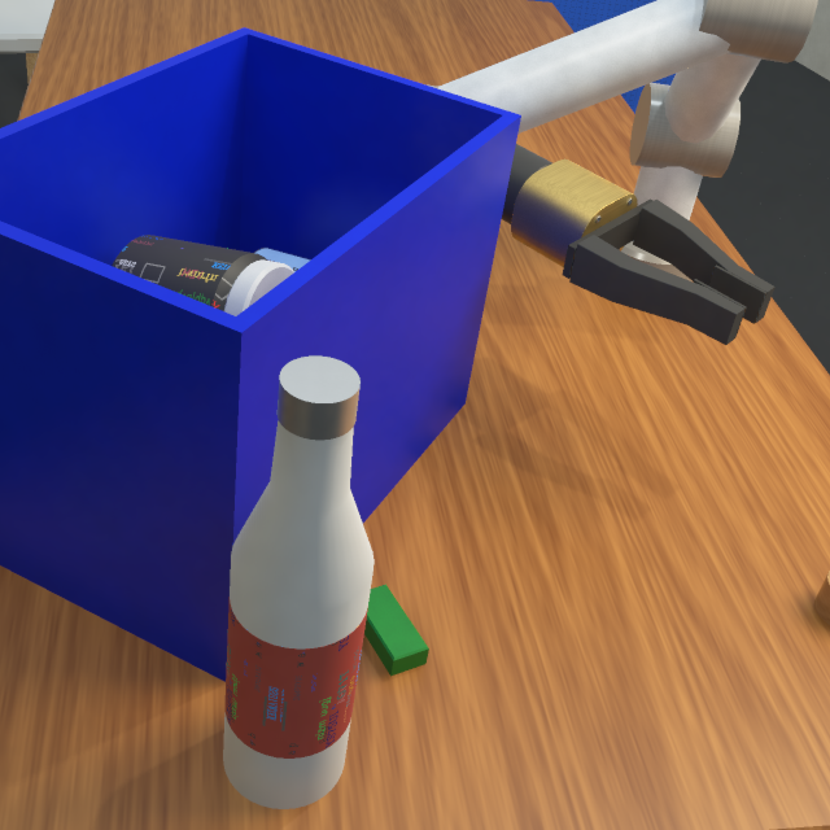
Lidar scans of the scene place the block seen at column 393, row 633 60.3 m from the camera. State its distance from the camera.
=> That 60.3 m doesn't fit this picture. I'd estimate 60.3 centimeters.
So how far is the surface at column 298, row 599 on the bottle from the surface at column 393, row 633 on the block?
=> 17 centimeters
